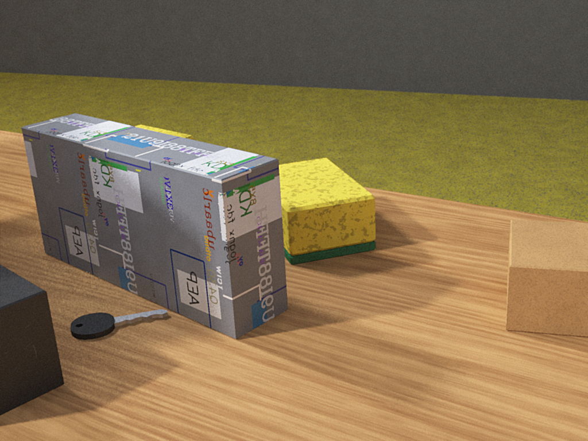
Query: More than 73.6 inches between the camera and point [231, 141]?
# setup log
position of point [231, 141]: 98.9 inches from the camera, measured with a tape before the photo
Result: yep
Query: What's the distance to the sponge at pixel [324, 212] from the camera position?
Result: roughly 16.3 inches
